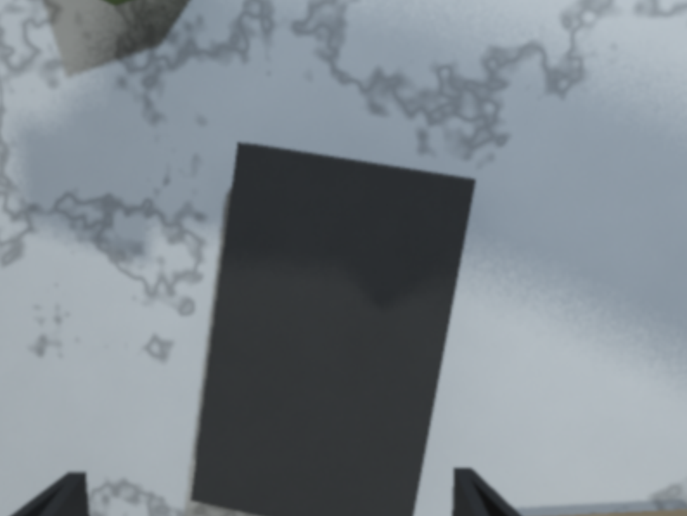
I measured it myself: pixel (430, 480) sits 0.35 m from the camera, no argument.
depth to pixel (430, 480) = 0.35 m.
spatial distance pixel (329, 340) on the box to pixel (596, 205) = 0.13 m.
